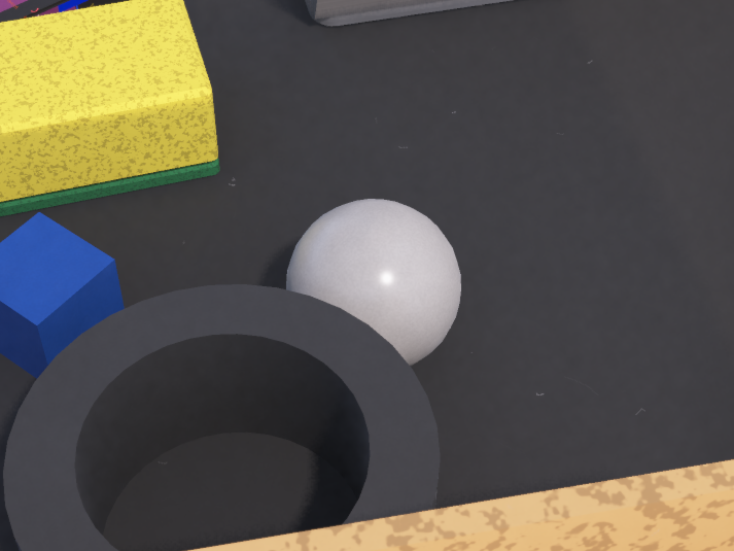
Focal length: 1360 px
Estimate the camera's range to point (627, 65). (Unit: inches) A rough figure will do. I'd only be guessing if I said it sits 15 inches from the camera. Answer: 21 inches
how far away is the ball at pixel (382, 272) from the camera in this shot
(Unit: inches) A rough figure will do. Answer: 15 inches
